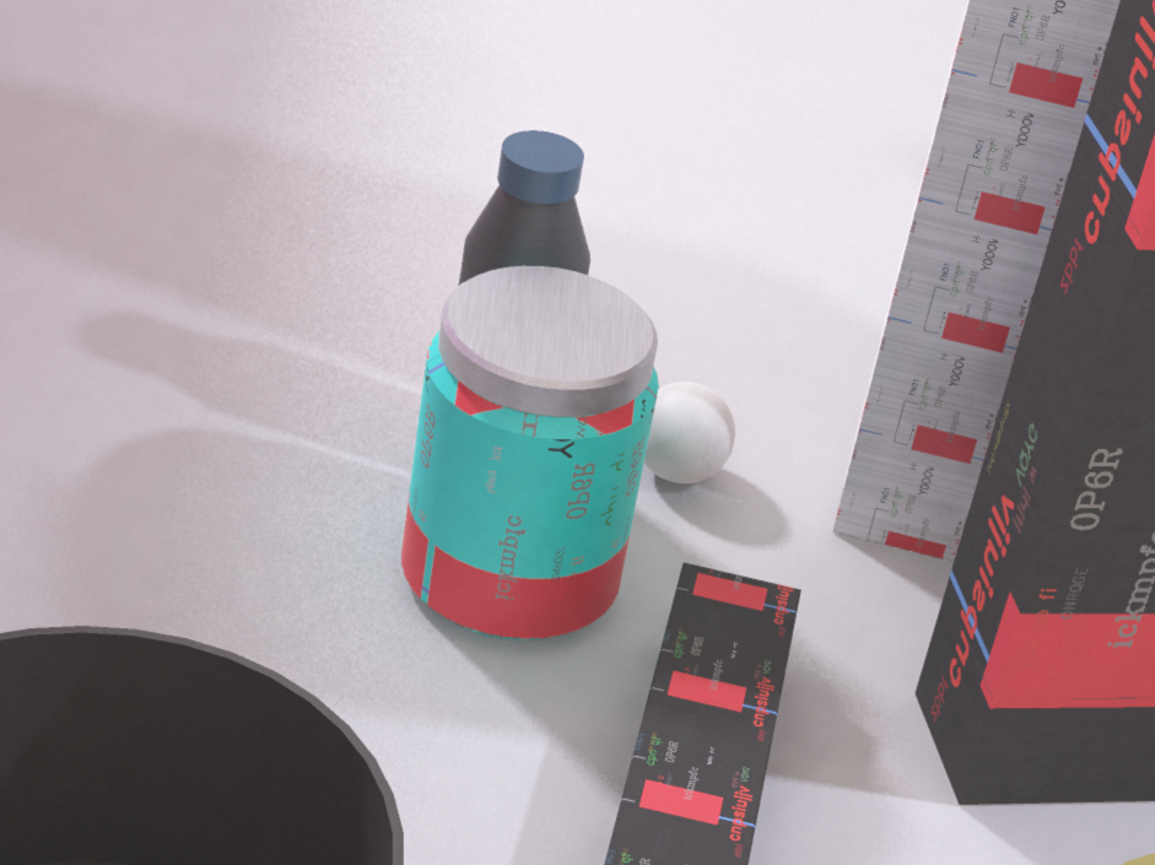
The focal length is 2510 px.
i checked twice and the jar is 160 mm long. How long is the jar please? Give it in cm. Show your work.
Physical size = 16.0 cm (your figure)
No estimate is needed, so the answer is 16.0 cm.
